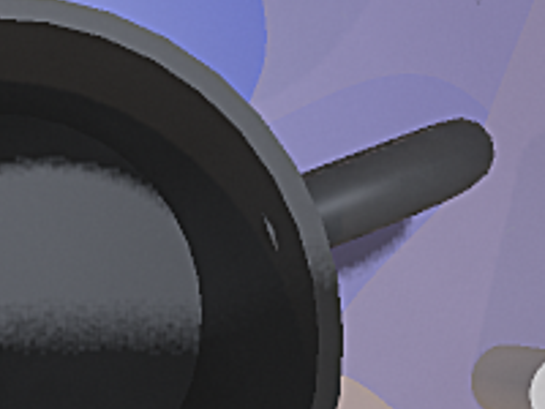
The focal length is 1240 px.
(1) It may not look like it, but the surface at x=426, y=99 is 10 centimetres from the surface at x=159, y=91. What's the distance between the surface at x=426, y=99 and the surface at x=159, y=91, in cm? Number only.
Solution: 10
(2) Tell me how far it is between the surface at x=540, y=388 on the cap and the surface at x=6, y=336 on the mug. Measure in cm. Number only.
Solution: 9.6
